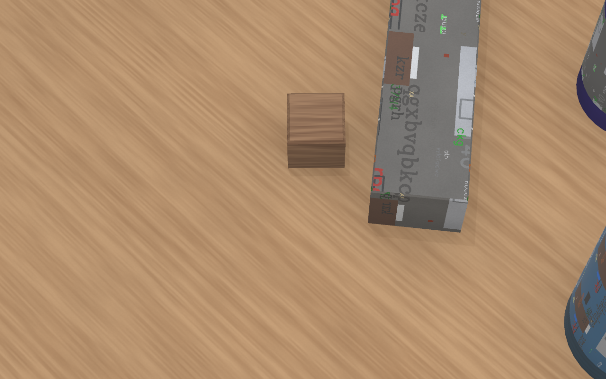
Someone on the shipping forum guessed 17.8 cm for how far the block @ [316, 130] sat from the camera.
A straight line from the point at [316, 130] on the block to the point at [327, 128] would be 0.6 cm long.
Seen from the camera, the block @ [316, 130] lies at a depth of 62.3 cm.
